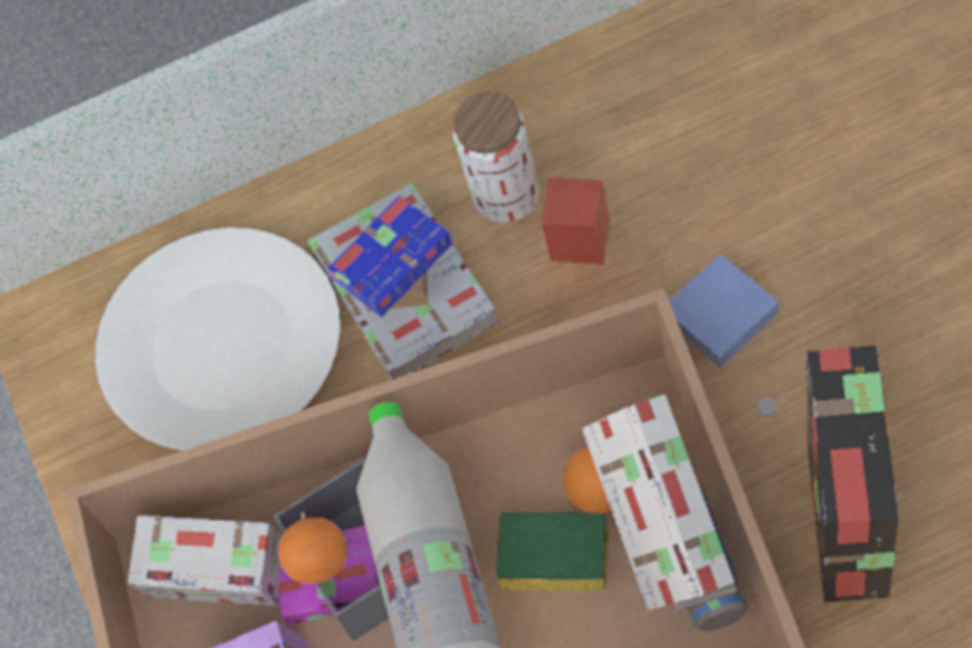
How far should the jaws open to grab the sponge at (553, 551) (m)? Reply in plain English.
Approximately 0.07 meters.

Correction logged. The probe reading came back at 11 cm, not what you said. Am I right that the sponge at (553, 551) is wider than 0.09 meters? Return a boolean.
true

